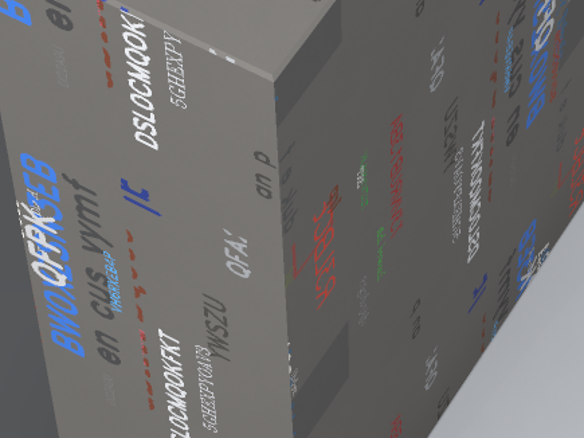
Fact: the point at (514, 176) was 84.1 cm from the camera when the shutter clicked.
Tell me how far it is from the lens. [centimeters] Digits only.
84.1
